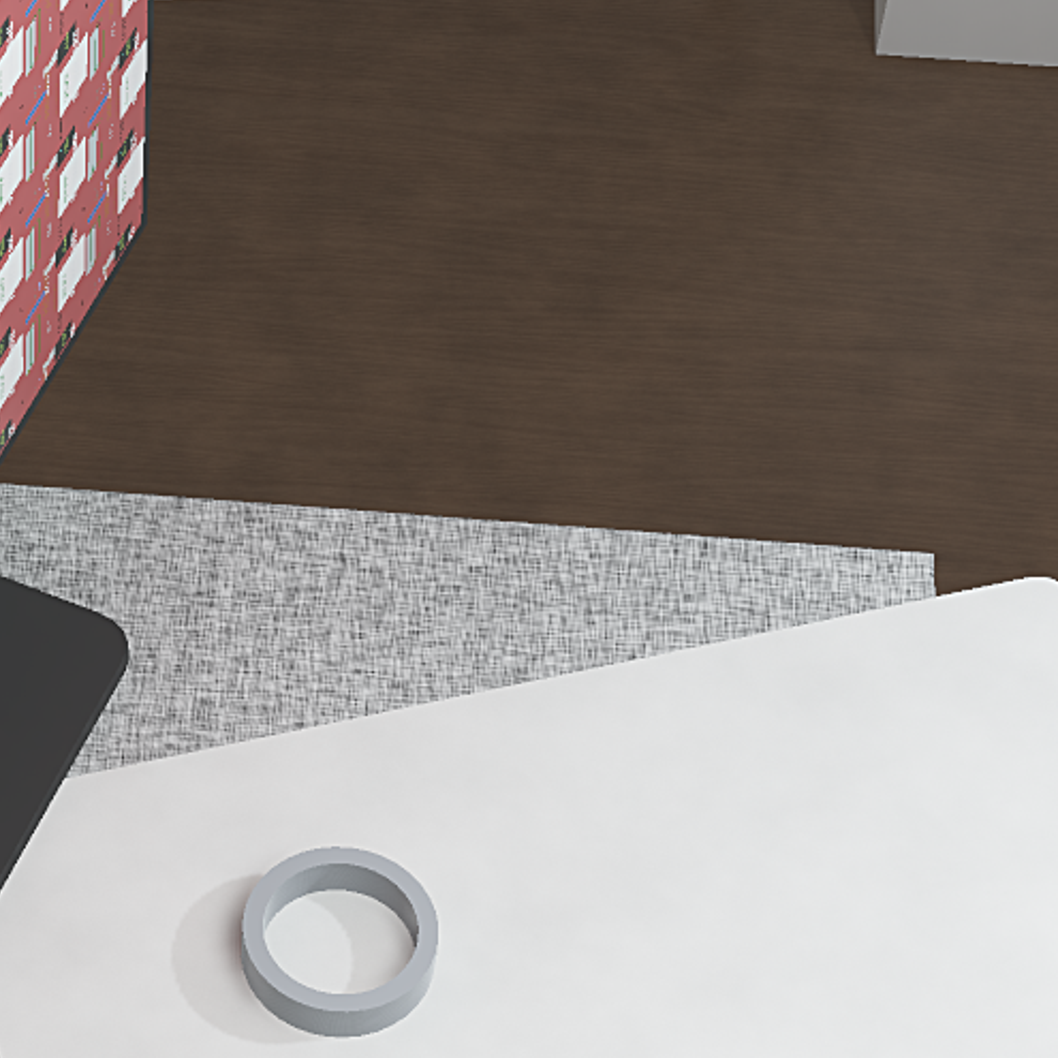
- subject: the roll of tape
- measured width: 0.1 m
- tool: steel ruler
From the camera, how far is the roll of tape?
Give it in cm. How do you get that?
True size = 10.0 cm (from the question)
Endpoints: (242, 941), (437, 941)
Size in the image = 437 - 242 = 195 px
Focal length ≈ 4700 px
Distance from the camera = focal length · true size / size in the image = 4700 · 10.0 / 195 = 241.0 cm
